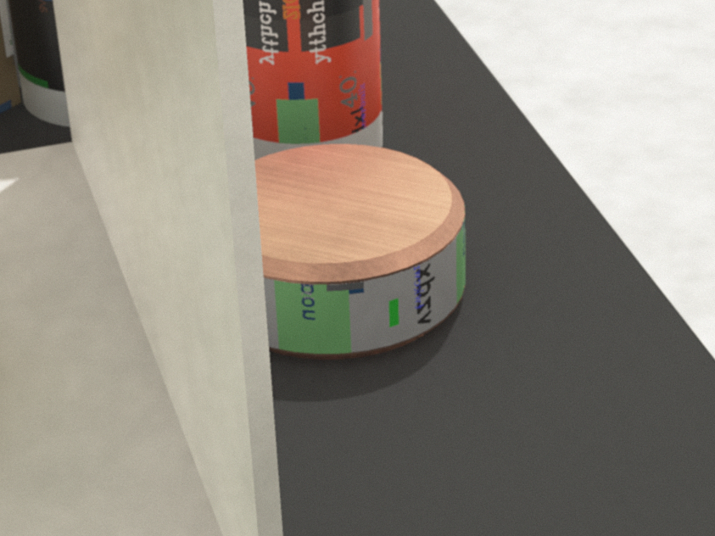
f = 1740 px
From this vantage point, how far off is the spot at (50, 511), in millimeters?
471

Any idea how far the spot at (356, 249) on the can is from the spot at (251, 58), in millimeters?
120

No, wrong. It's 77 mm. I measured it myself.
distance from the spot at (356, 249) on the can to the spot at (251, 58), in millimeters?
77

